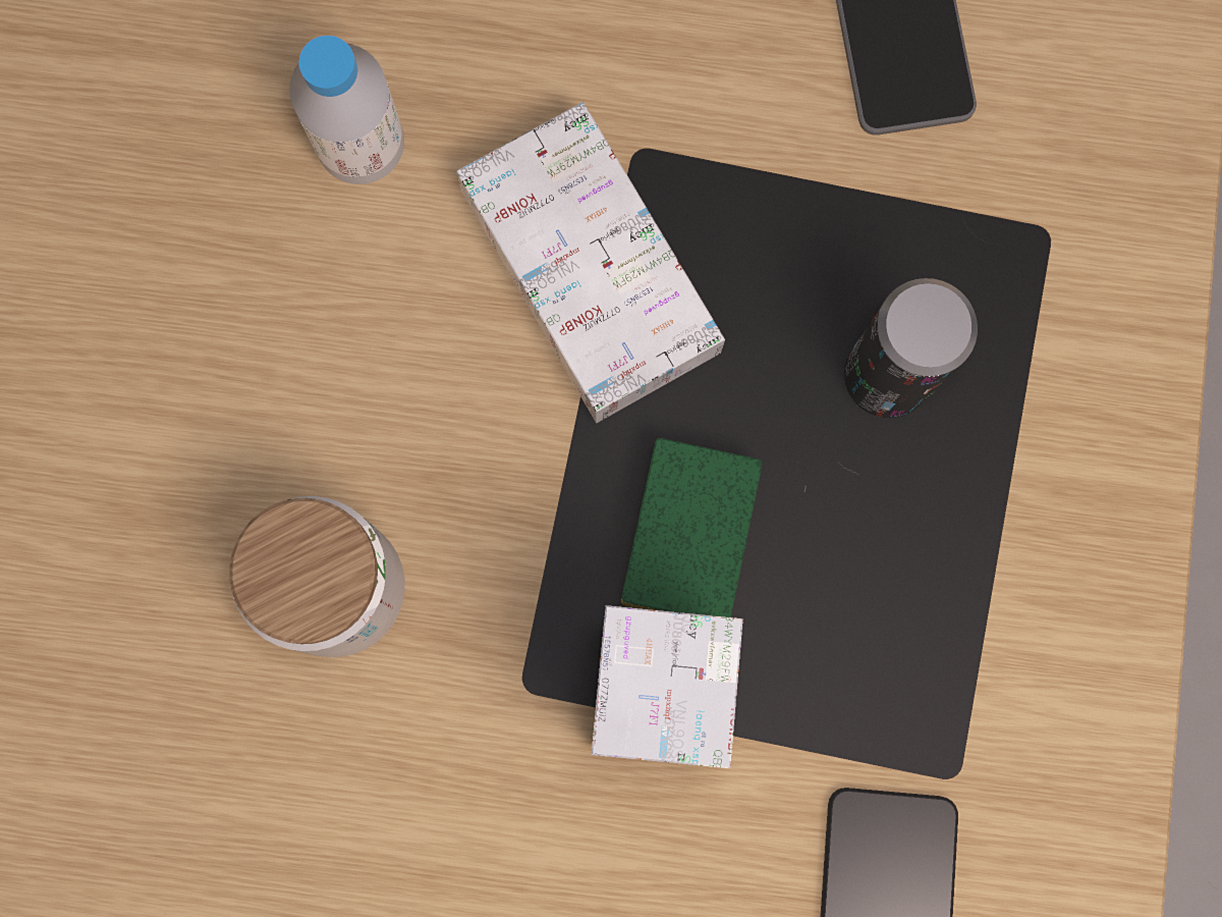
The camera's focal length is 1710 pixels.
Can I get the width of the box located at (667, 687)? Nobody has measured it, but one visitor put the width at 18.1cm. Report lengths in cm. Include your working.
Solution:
Distance ~ 81.3 cm
Edges: (599, 680), (736, 693)
Size in the image = sqrt((736 - 599)**2 + (693 - 680)**2) = 138 px
Real size = distance * size in the image / focal length = 81.3 * 138 / 1710 = 6.6 cm
